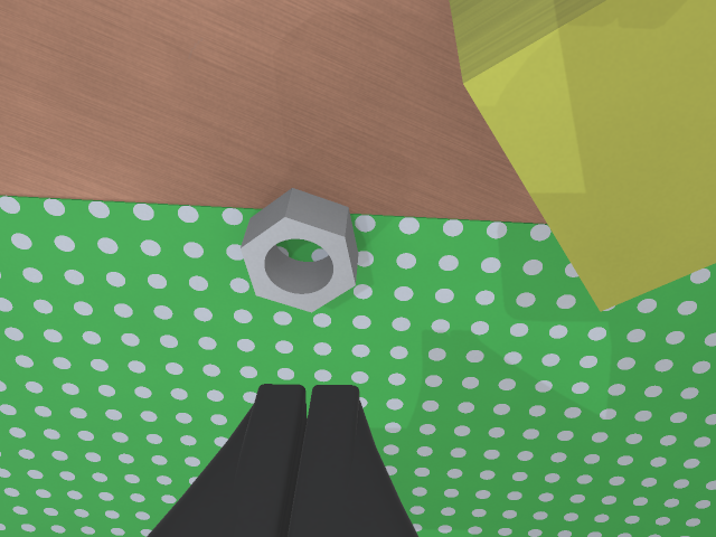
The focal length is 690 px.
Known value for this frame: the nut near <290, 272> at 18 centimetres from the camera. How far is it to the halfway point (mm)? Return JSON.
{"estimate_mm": 90}
